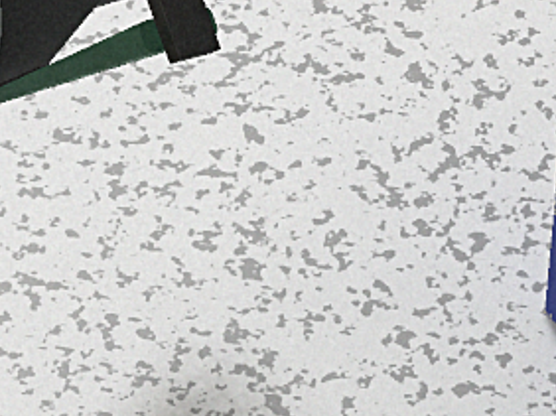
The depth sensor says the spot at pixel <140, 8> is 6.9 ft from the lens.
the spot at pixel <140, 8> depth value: 6.9 ft
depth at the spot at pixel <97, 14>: 6.9 ft
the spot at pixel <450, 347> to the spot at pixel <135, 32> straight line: 1 ft
